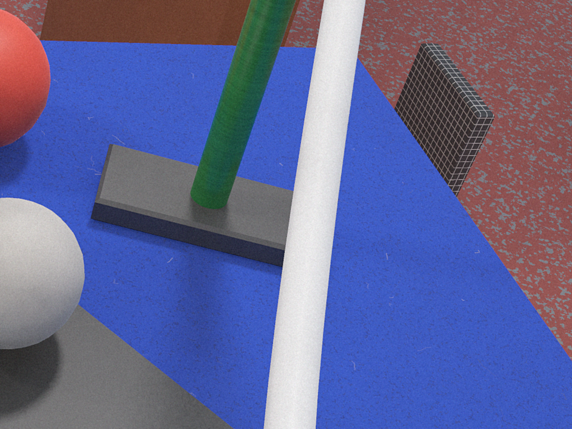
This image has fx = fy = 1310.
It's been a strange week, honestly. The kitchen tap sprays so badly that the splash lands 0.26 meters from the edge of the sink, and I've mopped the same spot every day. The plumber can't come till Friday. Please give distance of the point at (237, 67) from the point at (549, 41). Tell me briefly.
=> That's roughly 2.468 meters.
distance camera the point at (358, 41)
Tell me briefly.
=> Roughly 0.392 meters from the viewpoint.
